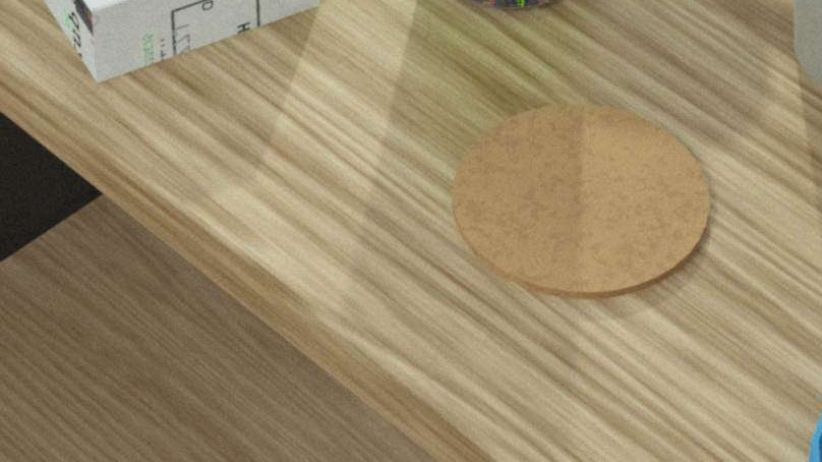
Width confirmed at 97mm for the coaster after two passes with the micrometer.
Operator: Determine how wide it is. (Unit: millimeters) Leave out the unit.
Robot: 97
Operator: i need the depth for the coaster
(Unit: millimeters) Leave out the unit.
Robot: 1156
